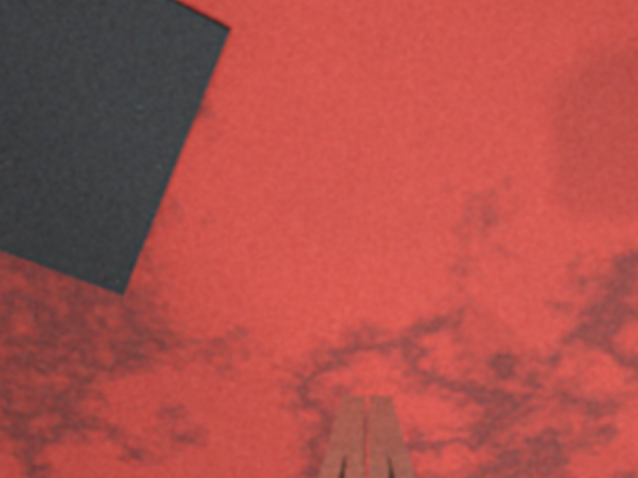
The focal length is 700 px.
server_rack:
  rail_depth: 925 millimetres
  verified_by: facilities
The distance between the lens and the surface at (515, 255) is 242 millimetres.
